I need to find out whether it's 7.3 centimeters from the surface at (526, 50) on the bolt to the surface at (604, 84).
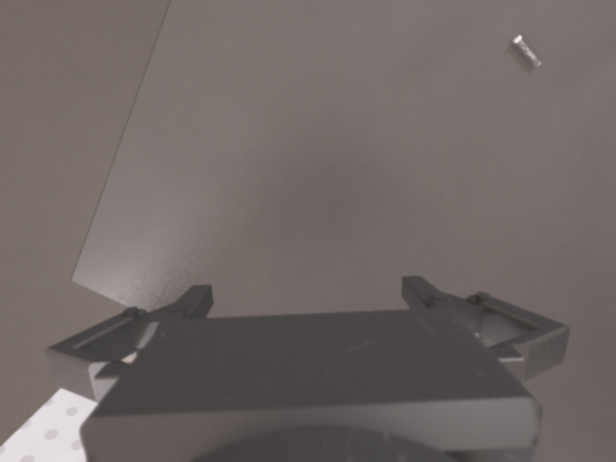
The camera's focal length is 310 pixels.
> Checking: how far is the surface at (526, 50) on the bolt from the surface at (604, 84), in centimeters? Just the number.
6.1
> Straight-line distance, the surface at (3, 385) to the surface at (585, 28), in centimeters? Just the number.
158.8
